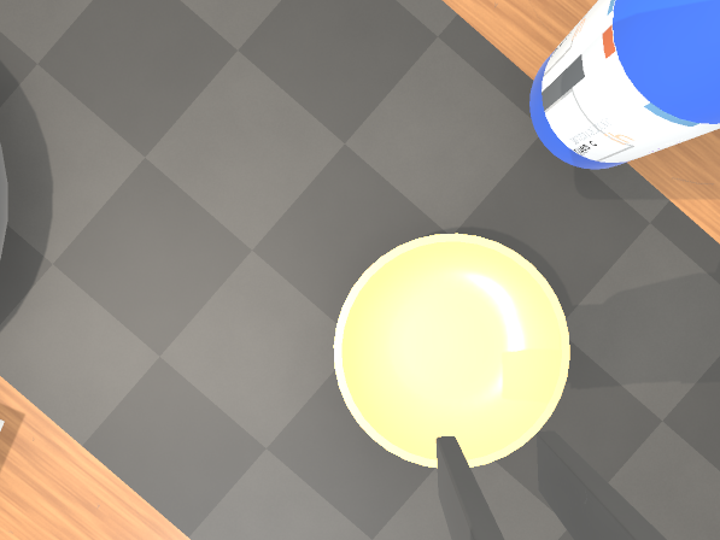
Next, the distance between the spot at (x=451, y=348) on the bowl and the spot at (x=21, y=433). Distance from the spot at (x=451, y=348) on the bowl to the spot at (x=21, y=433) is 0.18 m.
0.18 m
